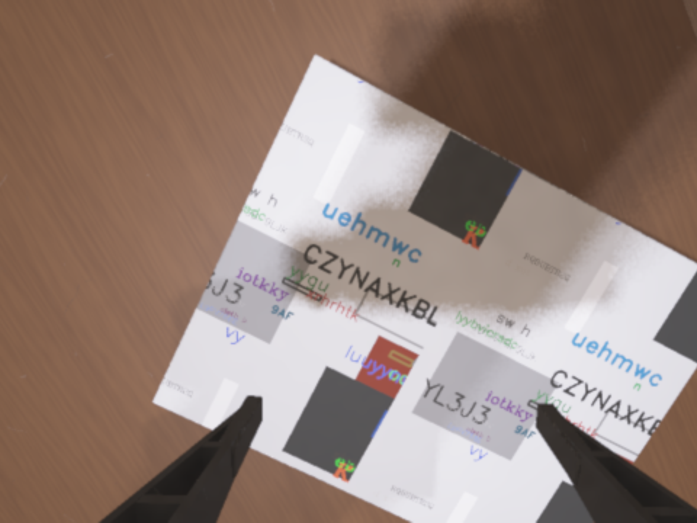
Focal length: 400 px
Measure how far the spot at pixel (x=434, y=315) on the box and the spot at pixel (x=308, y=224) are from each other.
approximately 77 millimetres

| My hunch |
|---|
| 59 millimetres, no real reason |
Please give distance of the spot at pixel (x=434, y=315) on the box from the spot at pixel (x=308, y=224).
approximately 77 millimetres

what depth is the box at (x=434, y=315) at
approximately 196 millimetres

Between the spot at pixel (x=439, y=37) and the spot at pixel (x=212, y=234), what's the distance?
approximately 166 millimetres

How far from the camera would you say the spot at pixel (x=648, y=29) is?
approximately 202 millimetres

